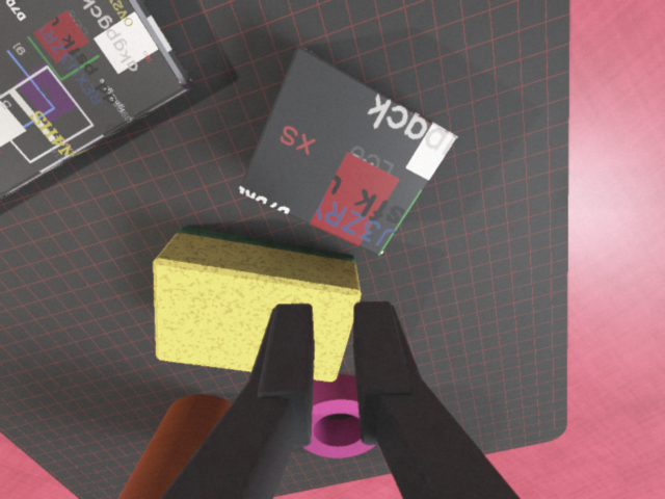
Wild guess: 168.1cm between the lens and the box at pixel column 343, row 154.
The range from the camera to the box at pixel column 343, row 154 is 12.8cm.
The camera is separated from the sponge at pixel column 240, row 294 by 15.4cm.
